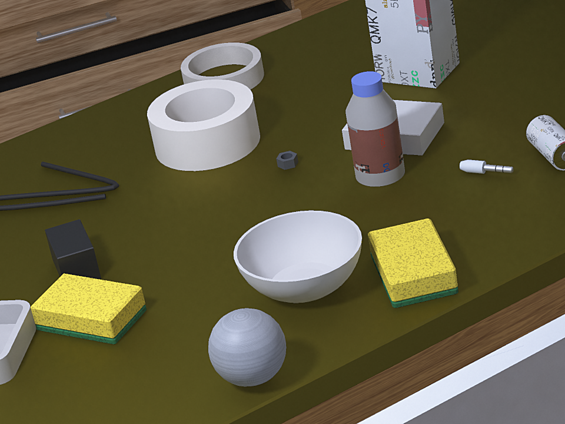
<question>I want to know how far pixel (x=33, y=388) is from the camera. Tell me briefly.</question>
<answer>It's 1.542 m away.</answer>
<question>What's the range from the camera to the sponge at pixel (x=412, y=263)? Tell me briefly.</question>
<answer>The depth is 1.569 m.</answer>
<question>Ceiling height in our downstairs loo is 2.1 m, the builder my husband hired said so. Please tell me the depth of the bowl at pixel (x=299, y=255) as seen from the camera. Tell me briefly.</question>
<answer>The depth is 1.643 m.</answer>
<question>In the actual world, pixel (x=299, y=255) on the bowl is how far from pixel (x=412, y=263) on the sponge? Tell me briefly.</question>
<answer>Around 0.126 m, point to point.</answer>
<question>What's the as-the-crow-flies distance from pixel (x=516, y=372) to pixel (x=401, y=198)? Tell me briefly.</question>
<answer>Roughly 0.612 m.</answer>
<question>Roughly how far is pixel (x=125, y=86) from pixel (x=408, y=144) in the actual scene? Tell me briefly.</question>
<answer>Roughly 1.646 m.</answer>
